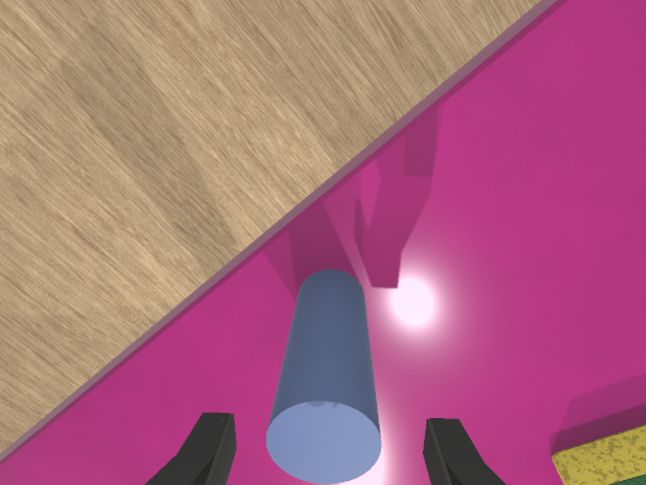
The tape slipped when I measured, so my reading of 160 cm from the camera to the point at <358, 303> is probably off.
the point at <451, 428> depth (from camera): 11 cm
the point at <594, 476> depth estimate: 16.9 cm
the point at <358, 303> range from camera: 13.8 cm
